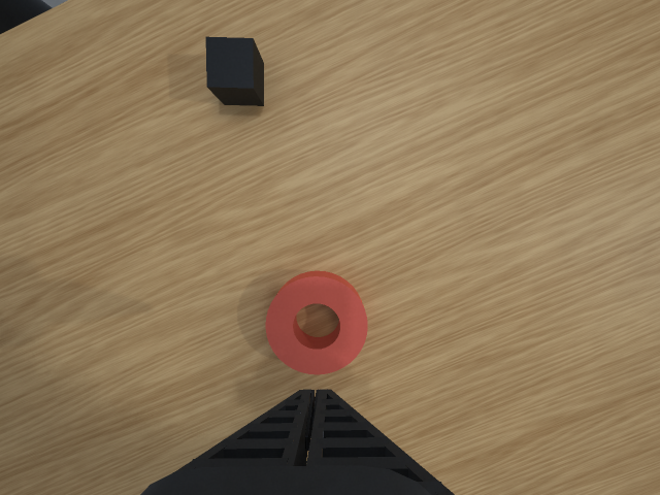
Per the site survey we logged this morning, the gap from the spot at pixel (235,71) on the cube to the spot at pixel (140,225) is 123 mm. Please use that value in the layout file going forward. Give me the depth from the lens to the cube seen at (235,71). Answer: The depth is 163 mm.
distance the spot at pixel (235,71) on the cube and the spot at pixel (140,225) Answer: Straight line: 123 mm.
